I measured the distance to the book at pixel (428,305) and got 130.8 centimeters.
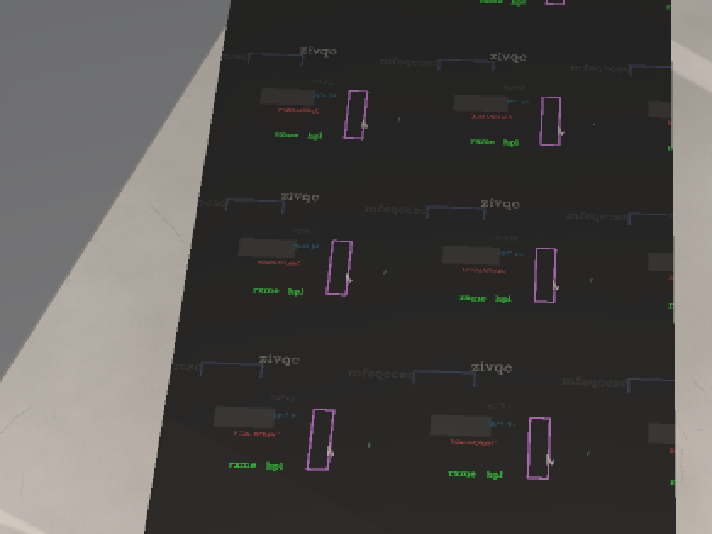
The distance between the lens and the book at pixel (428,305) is 130.8 centimeters.
